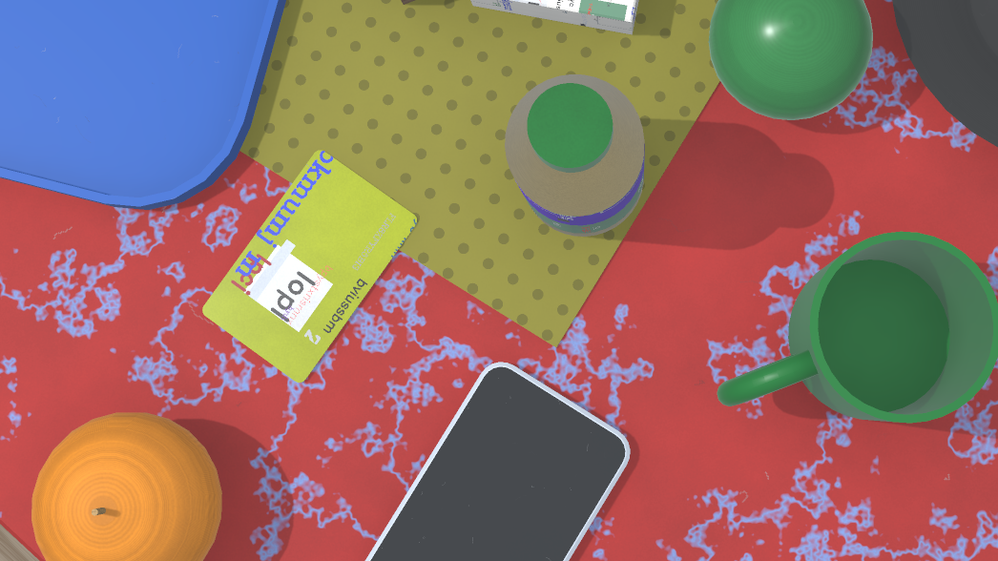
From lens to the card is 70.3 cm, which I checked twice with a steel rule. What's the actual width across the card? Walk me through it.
Distance from the camera ≈ 70.3 cm, as given
Endpoints: (259, 229), (360, 301)
Size in pixels = √((360 - 259)² + (301 - 229)²) = 124 px
Focal length ≈ 1790 px
Actual size = distance from the camera · size in pixels / focal length = 70.3 · 124 / 1790 = 4.9 cm
